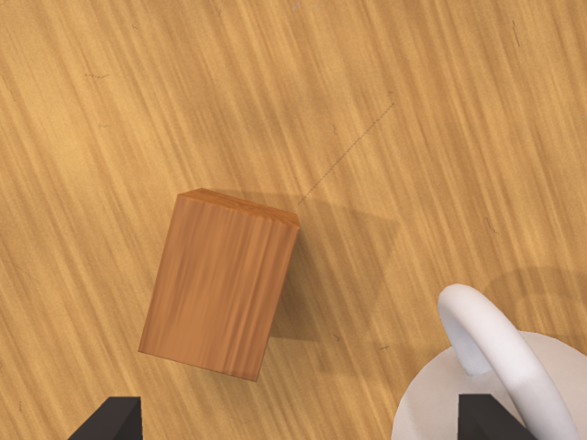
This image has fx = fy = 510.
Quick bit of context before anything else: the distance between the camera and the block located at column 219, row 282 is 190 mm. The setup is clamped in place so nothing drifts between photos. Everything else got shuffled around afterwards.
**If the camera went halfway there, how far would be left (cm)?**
That would be 9.5 cm.

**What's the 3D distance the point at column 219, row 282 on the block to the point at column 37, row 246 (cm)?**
I get 10.8 cm.

